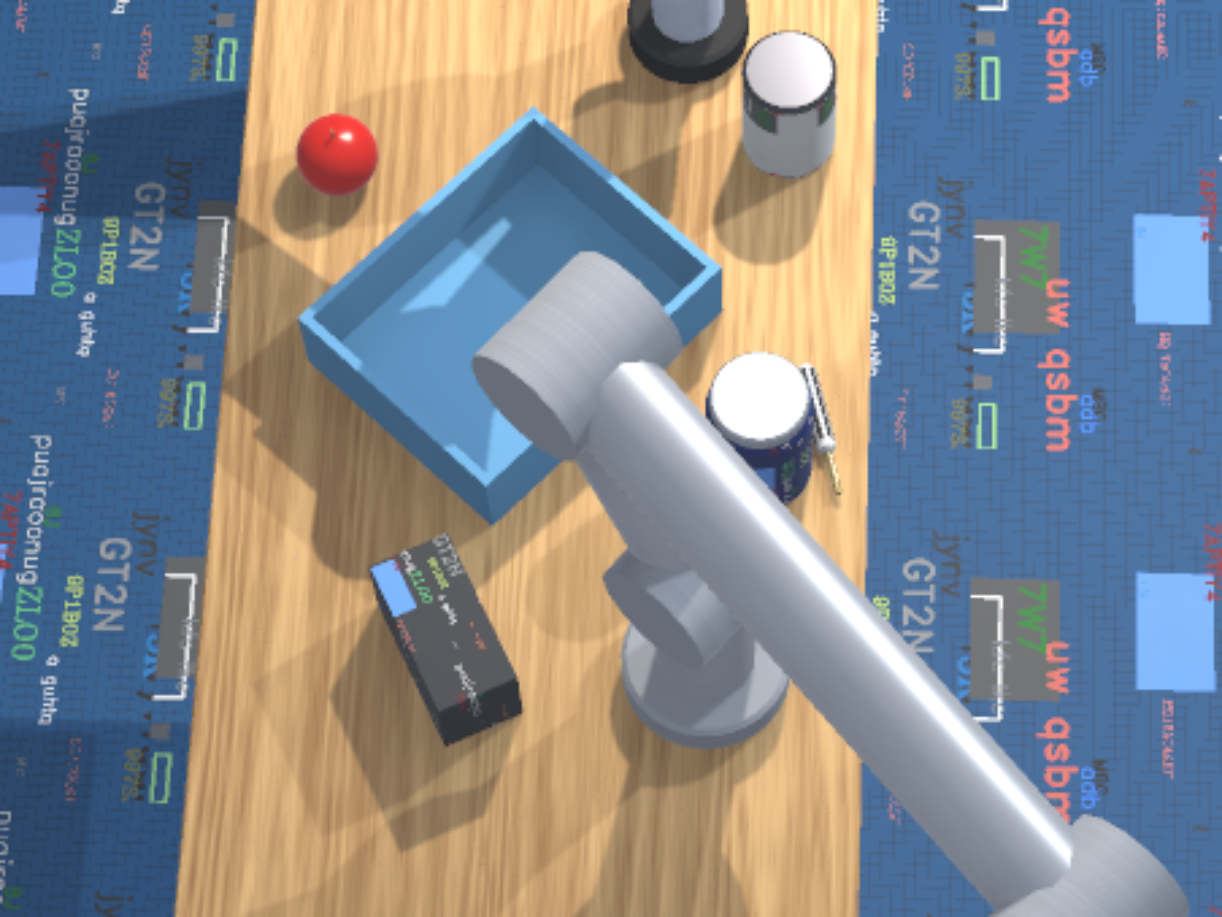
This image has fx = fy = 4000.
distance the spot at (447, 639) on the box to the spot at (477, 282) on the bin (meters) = 0.34
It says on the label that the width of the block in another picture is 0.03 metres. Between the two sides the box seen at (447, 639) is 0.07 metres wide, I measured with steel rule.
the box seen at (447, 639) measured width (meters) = 0.07
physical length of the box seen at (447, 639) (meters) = 0.15
